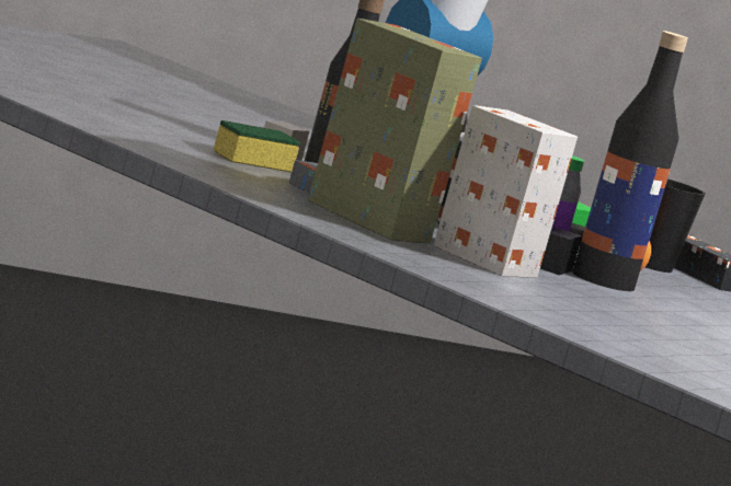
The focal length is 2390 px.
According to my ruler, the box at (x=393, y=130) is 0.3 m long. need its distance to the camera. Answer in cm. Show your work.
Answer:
Real span ≈ 30.0 cm (your figure)
Opposite edges: (366, 228), (420, 34)
Apparent span = √((420 - 366)² + (228 - 34)²) = 201 px
Distance = focal length · real span / apparent span = 2390 · 30.0 / 201 = 356.7 cm
